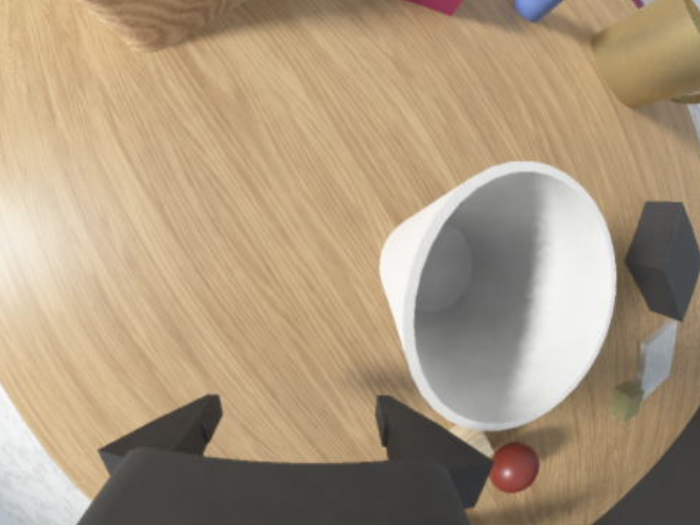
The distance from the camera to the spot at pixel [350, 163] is 7 inches.
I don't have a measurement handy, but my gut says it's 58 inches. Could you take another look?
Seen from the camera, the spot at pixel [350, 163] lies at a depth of 7 inches.
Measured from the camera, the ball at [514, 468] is 7 inches away.
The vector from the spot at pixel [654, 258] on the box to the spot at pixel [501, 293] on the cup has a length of 7 inches.
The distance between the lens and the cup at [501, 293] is 6 inches.
